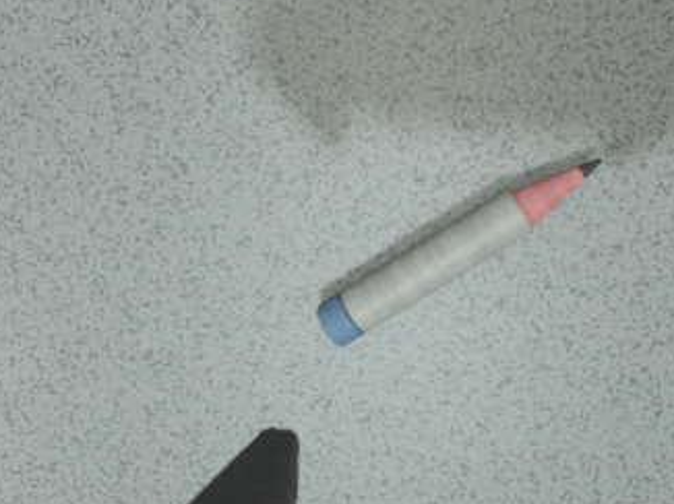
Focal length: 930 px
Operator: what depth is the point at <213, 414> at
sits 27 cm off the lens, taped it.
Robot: 27 cm.
